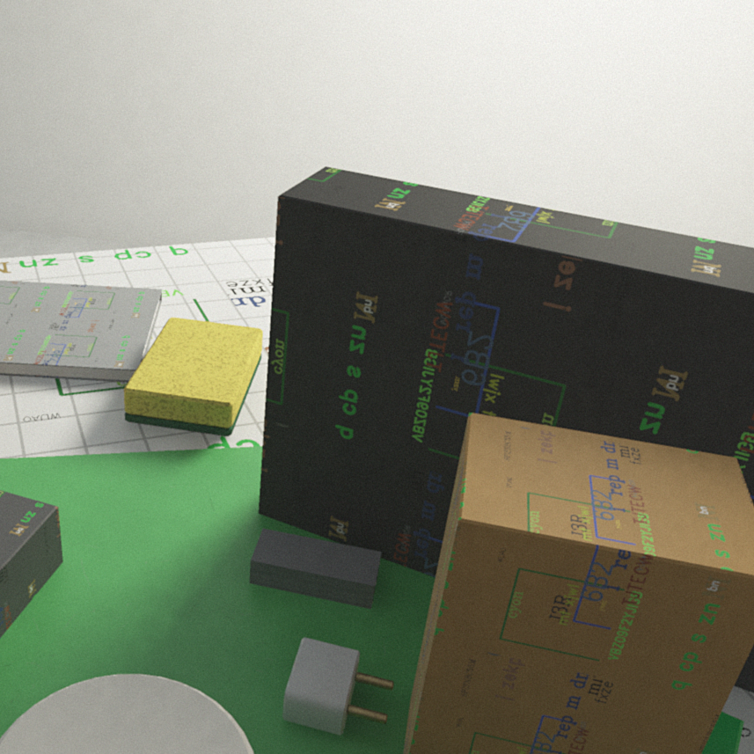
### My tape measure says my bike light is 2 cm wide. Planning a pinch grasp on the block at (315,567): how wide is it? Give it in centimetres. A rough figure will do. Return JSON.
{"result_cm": 3}

